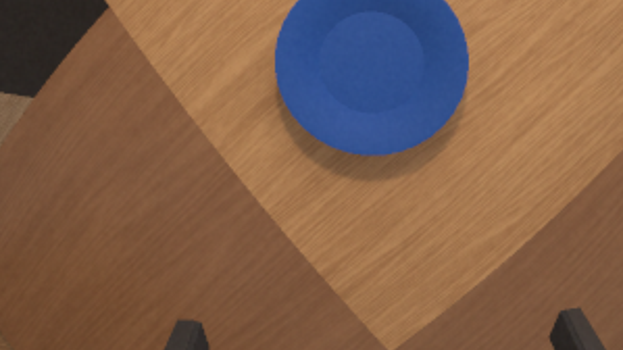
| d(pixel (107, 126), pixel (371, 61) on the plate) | 22.7 cm |
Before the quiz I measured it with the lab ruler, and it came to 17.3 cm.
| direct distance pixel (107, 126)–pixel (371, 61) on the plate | 17.3 cm |
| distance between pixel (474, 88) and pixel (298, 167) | 11.2 cm |
